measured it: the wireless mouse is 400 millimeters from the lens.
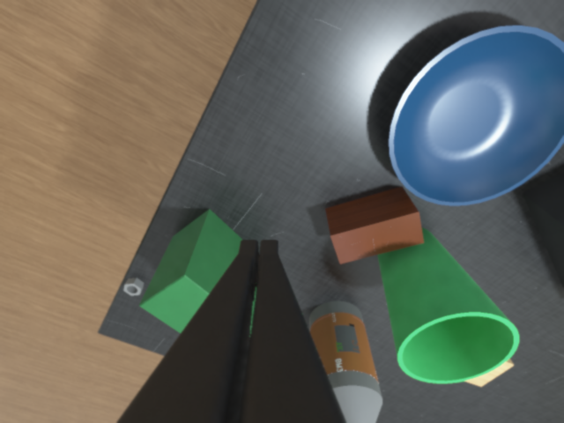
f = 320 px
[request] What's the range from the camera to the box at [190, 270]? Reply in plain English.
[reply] The depth at the box at [190, 270] is 218 millimeters.
